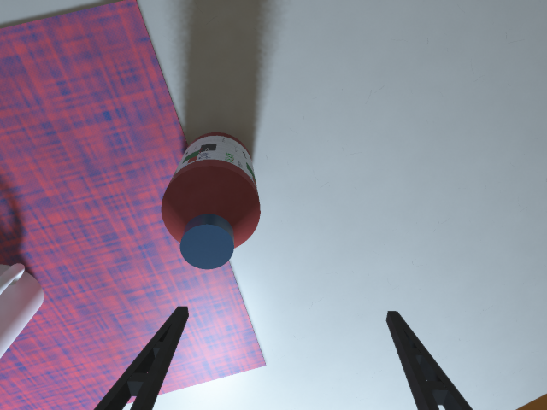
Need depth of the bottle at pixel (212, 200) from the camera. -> roughly 0.19 m
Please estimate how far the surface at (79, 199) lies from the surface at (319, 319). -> roughly 0.32 m
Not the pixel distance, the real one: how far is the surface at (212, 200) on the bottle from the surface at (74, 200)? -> roughly 0.2 m
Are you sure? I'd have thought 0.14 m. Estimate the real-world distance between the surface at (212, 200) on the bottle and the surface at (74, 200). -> roughly 0.2 m
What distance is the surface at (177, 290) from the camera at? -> roughly 0.37 m
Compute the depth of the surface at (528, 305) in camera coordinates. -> roughly 0.46 m
